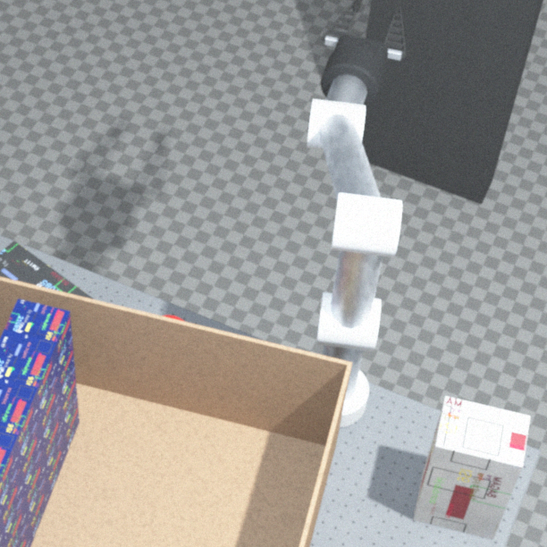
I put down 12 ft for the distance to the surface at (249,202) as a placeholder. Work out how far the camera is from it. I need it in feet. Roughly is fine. Its depth is about 10 ft.
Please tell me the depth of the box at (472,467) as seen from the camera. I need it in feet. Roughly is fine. Depth: 5 ft.
